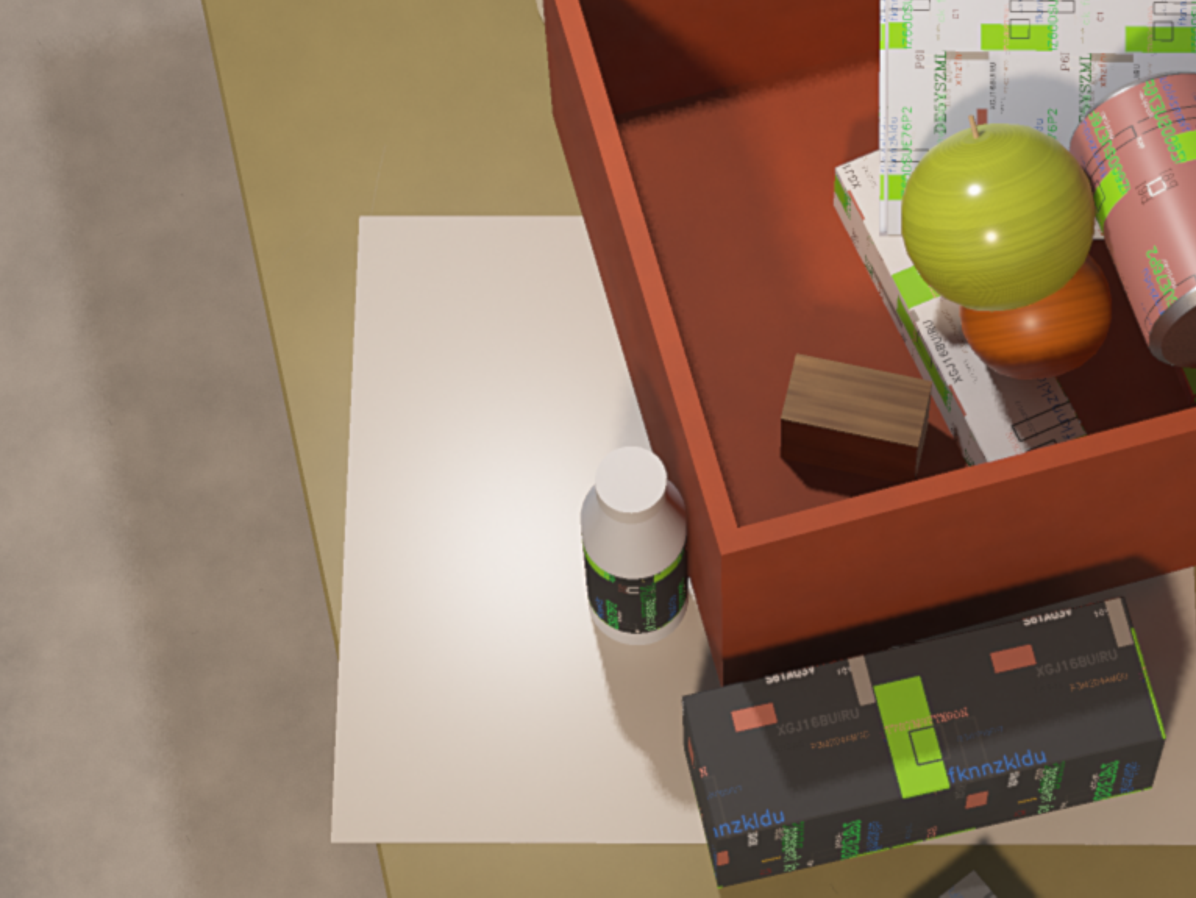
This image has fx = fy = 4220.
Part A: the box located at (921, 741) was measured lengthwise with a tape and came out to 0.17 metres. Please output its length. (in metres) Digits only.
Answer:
0.17
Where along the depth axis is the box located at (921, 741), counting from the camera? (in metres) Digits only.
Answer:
1.52
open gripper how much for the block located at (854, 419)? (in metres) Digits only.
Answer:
0.05
